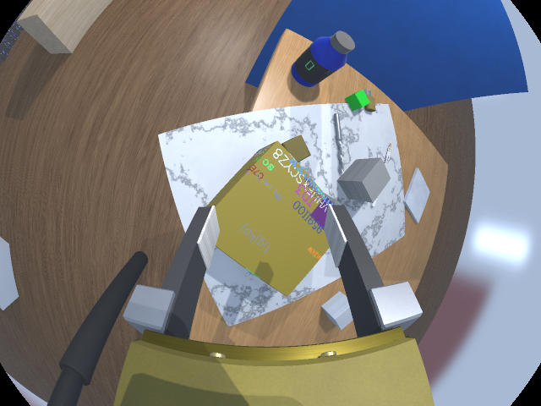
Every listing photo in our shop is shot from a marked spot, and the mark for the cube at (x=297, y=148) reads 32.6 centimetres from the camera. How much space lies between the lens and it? 32.6 centimetres
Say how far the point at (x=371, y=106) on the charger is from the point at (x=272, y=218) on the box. ~38.4 centimetres
